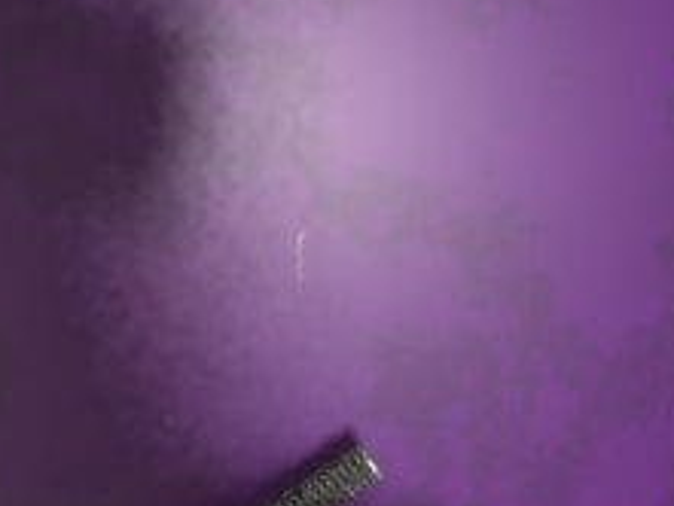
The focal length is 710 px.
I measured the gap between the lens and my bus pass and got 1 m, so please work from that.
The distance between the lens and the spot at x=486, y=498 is 0.165 m.
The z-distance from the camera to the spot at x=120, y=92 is 0.131 m.
